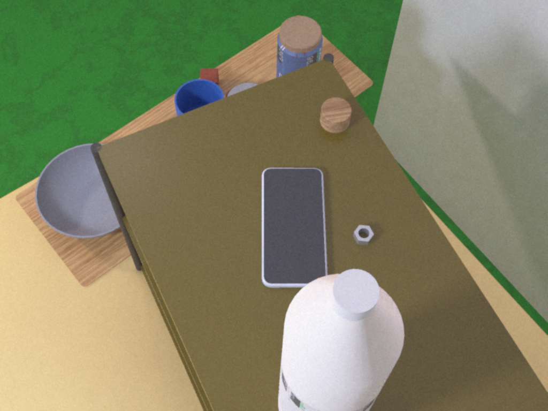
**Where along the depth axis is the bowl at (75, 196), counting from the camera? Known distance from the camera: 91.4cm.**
91.4cm

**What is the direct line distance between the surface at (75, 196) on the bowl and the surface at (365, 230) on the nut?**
approximately 44.1cm

